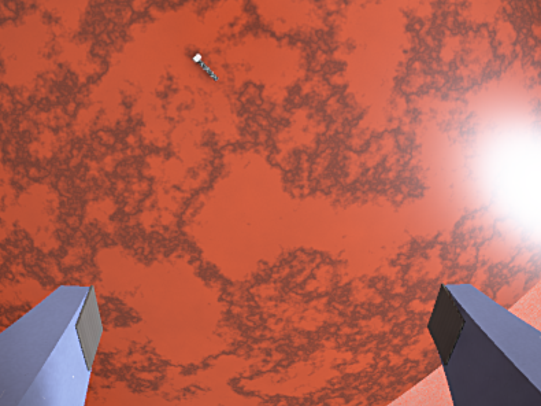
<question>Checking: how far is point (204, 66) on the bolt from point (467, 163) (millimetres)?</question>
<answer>Measured point to point, point (204, 66) on the bolt and point (467, 163) are 191 mm apart.</answer>
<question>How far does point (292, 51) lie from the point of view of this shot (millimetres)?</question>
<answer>The depth at point (292, 51) is 255 mm.</answer>
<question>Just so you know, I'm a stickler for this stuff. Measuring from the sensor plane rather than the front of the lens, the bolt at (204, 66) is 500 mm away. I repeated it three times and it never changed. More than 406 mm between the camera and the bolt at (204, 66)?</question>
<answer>yes</answer>
